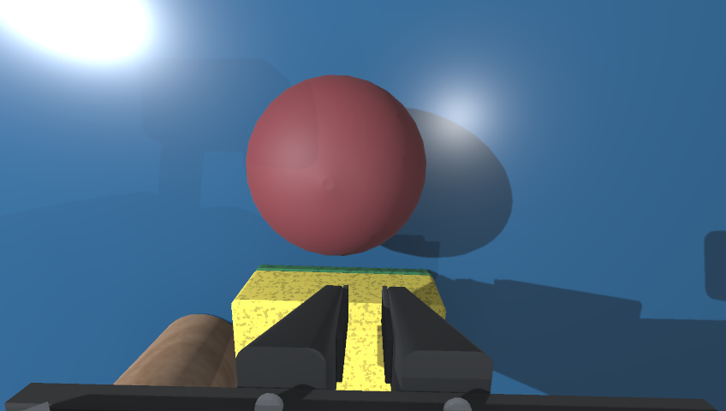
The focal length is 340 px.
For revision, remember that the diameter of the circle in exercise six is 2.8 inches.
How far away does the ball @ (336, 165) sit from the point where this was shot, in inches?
The camera sees the ball @ (336, 165) at a depth of 3.8 inches.

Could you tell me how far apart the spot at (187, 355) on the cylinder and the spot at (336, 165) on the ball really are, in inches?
A string stretched from the spot at (187, 355) on the cylinder to the spot at (336, 165) on the ball would measure 4.8 inches.

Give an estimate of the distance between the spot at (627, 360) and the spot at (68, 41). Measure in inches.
A straight line from the spot at (627, 360) to the spot at (68, 41) would be 12.7 inches long.

